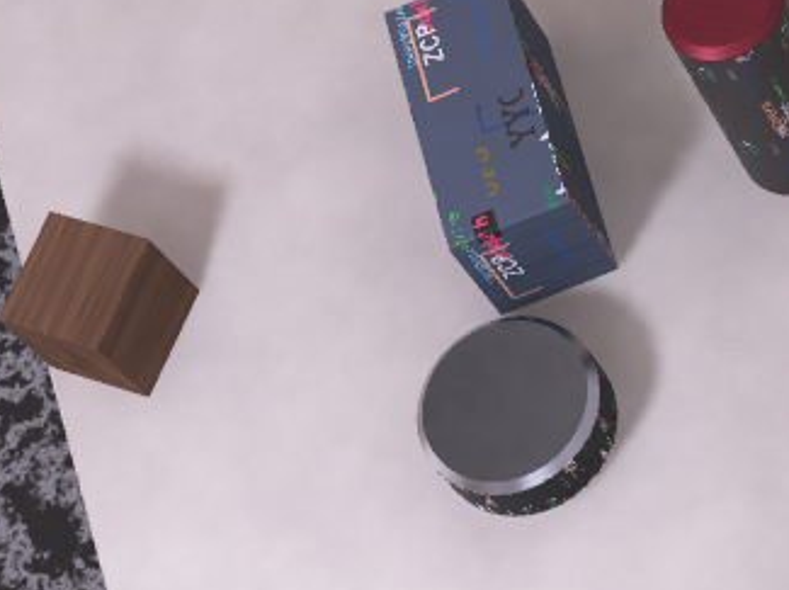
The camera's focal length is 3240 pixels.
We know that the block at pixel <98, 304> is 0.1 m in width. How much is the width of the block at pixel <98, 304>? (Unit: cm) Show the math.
True size = 10.0 cm (given)
No estimate is needed, so the answer is 10.0 cm.
